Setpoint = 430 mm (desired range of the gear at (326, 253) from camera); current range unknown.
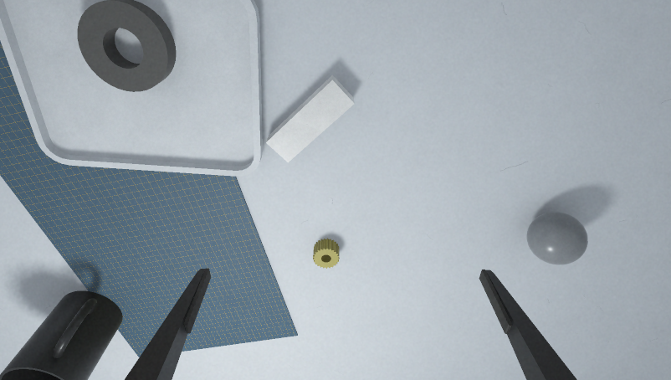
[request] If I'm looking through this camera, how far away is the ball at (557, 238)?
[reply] roughly 378 mm
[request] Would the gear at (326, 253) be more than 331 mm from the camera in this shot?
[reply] yes
